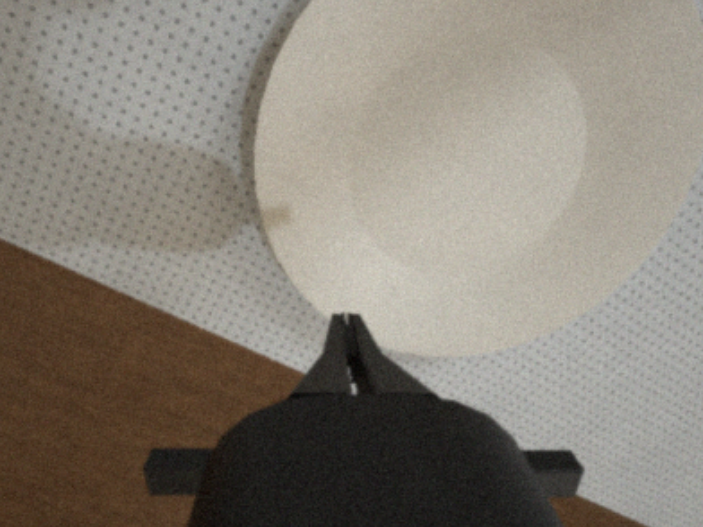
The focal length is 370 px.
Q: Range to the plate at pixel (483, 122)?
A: 0.225 meters
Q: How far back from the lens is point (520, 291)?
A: 0.271 meters
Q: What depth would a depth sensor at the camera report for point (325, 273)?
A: 0.242 meters
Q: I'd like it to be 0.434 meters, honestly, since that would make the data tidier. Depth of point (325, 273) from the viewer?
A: 0.242 meters
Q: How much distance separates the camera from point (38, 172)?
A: 0.208 meters
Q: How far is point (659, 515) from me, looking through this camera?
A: 0.419 meters
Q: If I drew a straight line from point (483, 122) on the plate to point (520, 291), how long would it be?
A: 0.119 meters
